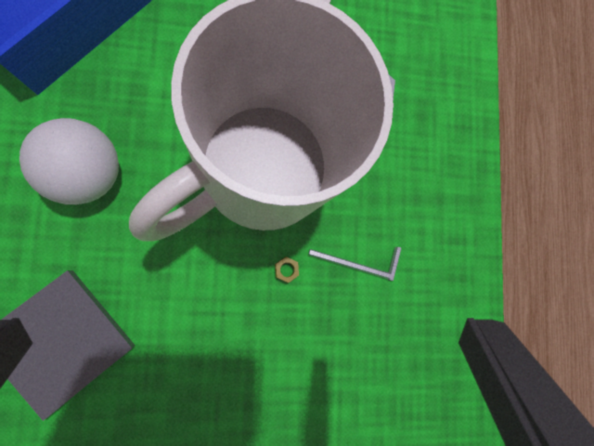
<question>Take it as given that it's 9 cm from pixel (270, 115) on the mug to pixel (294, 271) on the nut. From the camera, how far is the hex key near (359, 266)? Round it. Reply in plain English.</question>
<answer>Seen from the camera, the hex key near (359, 266) lies at a depth of 22 cm.</answer>
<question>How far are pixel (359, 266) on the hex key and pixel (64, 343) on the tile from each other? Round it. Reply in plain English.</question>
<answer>The distance from pixel (359, 266) on the hex key to pixel (64, 343) on the tile is 16 cm.</answer>
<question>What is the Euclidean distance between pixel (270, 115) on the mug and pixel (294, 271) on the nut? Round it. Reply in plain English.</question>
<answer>Measured in 3D, the distance from pixel (270, 115) on the mug to pixel (294, 271) on the nut is 9 cm.</answer>
